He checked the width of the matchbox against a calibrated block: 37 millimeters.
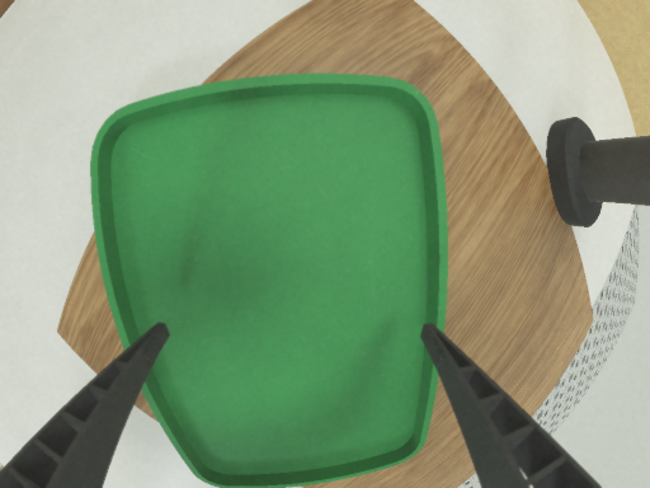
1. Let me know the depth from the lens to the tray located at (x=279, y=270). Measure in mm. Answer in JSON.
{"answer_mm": 106}
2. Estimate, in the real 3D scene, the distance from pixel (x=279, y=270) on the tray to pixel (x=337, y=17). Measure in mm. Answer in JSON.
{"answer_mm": 131}
